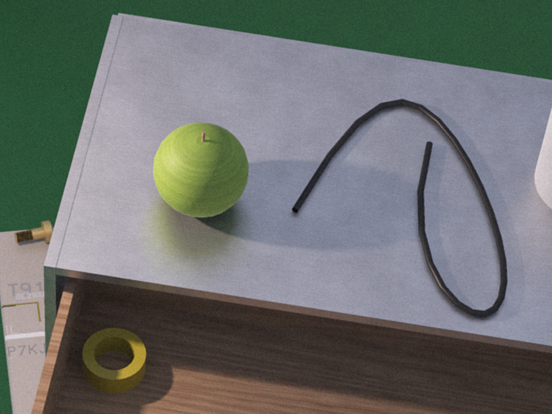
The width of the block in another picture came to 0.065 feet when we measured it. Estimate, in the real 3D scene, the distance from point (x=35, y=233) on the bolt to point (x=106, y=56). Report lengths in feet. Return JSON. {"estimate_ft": 1.5}
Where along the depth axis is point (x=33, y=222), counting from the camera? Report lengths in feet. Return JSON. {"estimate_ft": 10.3}
